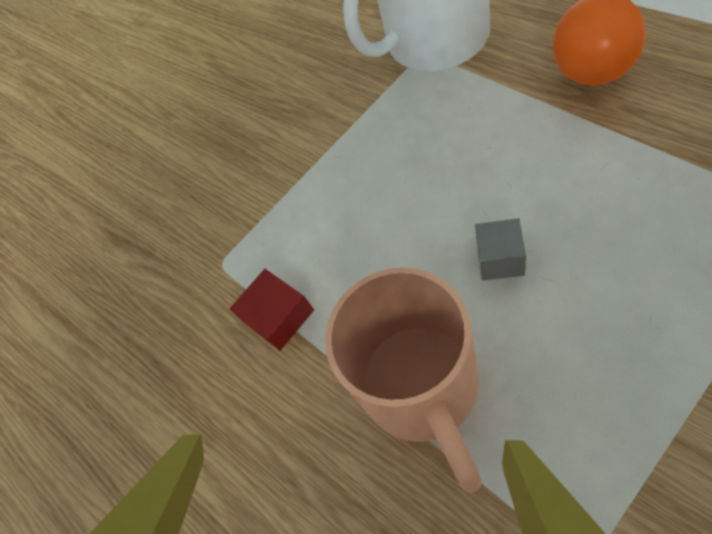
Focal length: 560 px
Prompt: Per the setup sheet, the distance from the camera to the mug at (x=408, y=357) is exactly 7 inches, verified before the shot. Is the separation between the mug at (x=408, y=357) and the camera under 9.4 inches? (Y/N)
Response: Y

